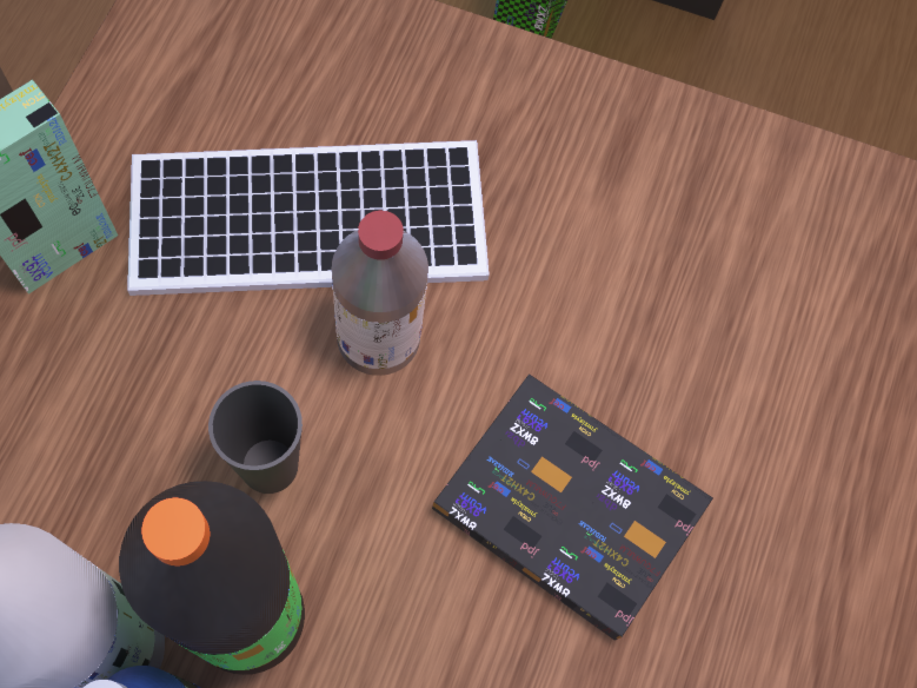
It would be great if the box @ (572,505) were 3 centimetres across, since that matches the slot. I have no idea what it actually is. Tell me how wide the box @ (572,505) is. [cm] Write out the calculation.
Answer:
Depth: about 78.8 cm
Opposite edges: (478, 442), (665, 570)
Size in the image = sqrt((665 - 478)^2 + (570 - 442)^2) = 227 px
Focal length: about 1040 px
Real size = depth * size in the image / focal length = 78.8 * 227 / 1040 = 17.2 cm
